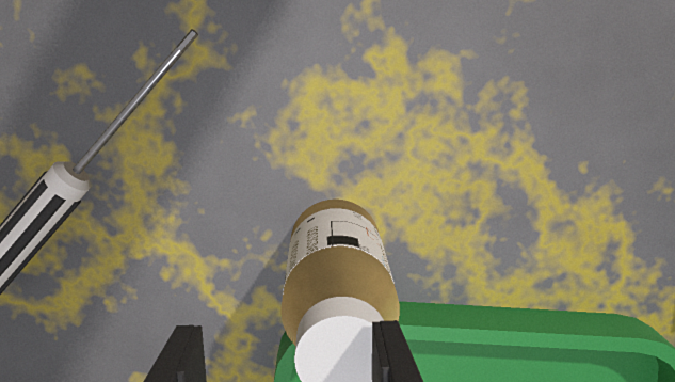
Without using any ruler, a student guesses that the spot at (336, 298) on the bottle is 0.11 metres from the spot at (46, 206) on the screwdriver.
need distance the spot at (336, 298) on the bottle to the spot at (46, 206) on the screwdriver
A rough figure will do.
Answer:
0.14 metres
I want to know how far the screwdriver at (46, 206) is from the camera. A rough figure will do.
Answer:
0.24 metres
